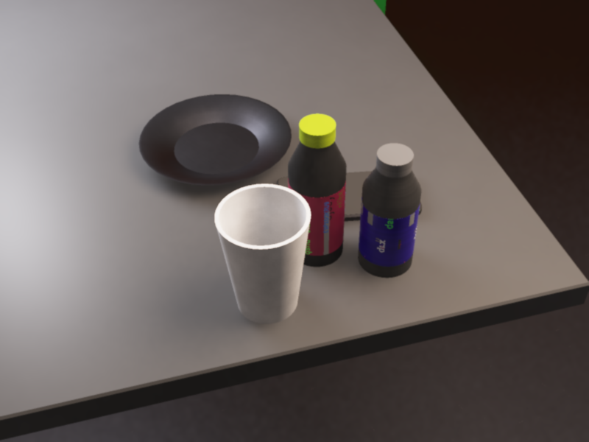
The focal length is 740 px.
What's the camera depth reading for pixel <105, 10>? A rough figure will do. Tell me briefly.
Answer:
The range from the camera to pixel <105, 10> is 106 cm.
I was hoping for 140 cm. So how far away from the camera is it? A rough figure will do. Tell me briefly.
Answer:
The camera sees pixel <105, 10> at a depth of 106 cm.
